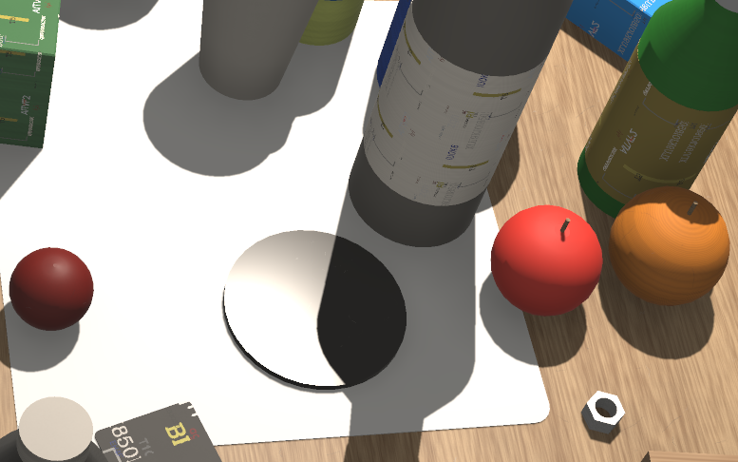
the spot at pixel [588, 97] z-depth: 114.2cm.
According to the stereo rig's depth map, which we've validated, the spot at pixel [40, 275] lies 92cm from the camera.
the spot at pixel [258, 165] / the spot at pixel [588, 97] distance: 22.4cm.
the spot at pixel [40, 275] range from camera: 92cm.
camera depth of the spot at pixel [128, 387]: 94.1cm.
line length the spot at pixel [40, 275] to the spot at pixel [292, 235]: 15.7cm.
